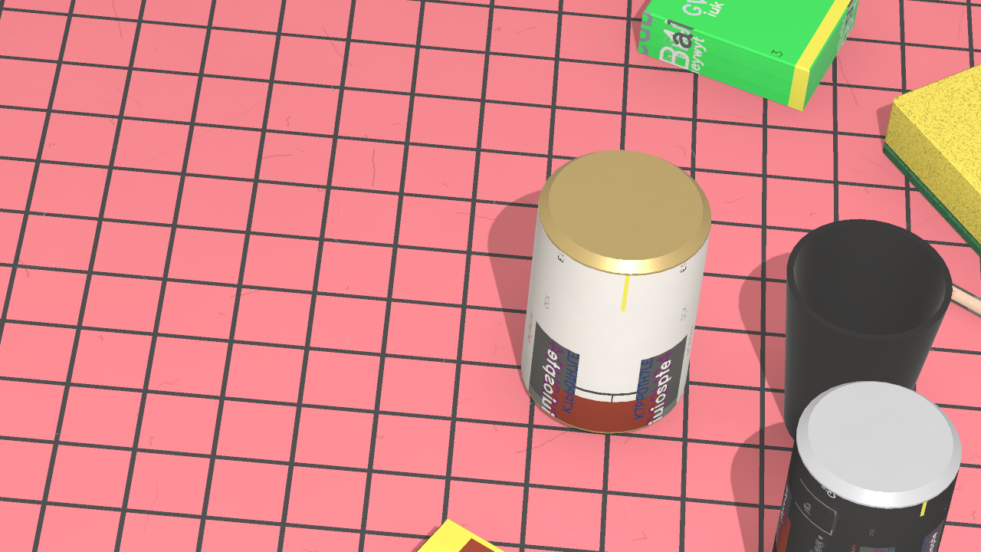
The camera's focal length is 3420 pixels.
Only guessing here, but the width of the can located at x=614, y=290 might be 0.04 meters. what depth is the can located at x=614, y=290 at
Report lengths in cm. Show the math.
Actual span ≈ 7.3 cm
Opposite edges: (529, 282), (698, 300)
Apparent span = sqrt((698 - 529)^2 + (300 - 282)^2) = 170 px
Depth = focal length * actual span / apparent span = 3420 * 7.3 / 170 = 146.9 cm
